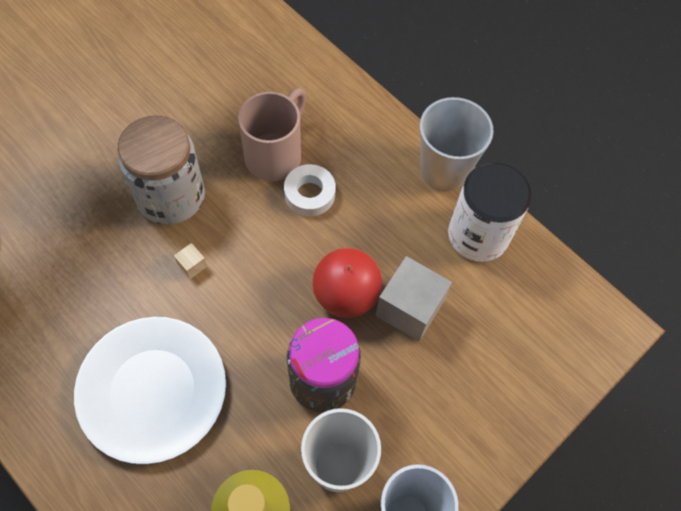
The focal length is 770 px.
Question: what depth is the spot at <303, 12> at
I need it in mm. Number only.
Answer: 1857

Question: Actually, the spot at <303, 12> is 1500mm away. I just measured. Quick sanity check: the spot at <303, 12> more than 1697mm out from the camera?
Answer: No.

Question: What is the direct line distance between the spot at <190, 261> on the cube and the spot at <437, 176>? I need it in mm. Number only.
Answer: 247

